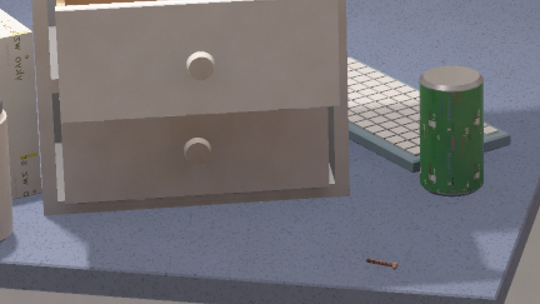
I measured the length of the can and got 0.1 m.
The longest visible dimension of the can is 0.1 m.
